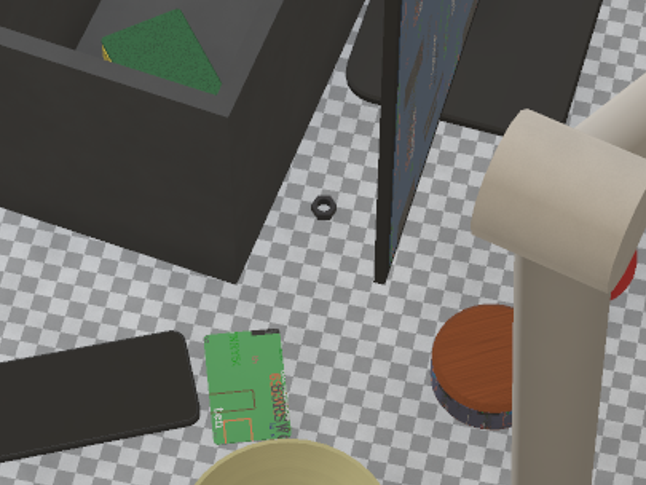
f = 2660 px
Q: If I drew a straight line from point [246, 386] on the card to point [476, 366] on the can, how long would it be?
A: 0.16m
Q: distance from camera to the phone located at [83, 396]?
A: 1.85m
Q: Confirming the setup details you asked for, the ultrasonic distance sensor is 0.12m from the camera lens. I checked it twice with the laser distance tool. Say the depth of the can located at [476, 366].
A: 1.83m
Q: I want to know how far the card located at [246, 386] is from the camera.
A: 1.86m
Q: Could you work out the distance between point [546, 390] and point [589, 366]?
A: 0.03m
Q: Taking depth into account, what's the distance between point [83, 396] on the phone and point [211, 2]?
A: 0.35m
